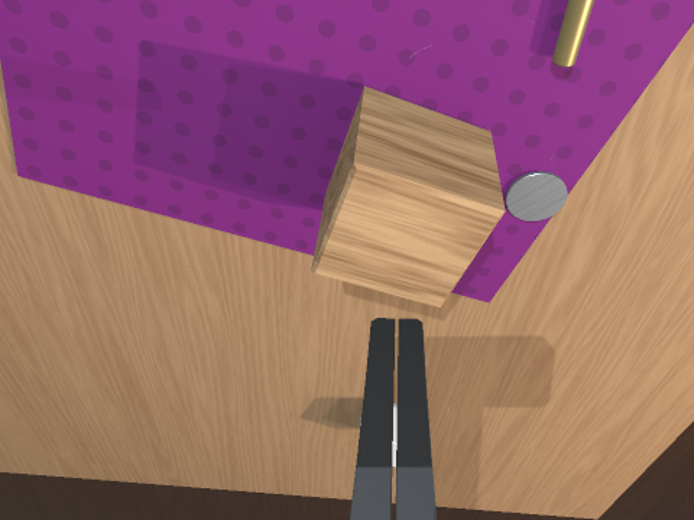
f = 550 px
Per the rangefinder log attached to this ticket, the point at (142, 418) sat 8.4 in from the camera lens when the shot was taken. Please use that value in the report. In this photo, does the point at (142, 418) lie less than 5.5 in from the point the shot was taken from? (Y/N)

N

